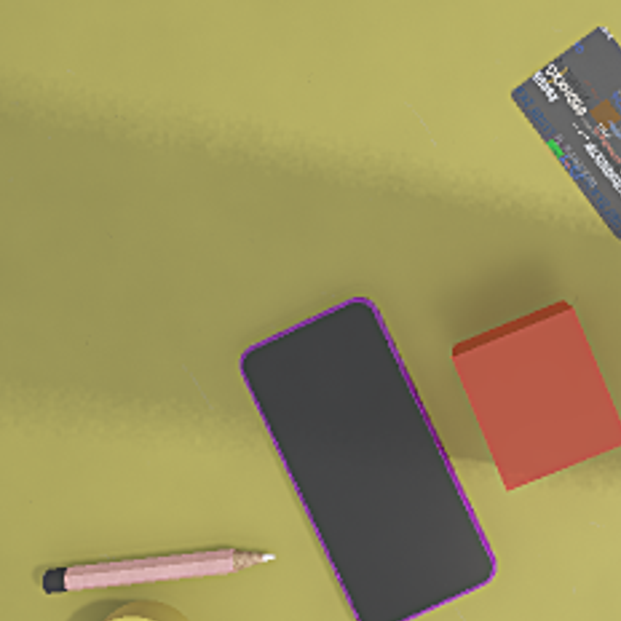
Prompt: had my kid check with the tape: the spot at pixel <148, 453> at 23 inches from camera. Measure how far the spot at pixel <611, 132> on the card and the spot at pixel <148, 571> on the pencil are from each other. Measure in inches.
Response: 14.6

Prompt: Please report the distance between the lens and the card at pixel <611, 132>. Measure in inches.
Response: 20.5

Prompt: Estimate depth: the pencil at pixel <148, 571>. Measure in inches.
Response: 22.7

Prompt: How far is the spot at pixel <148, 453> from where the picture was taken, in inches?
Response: 23

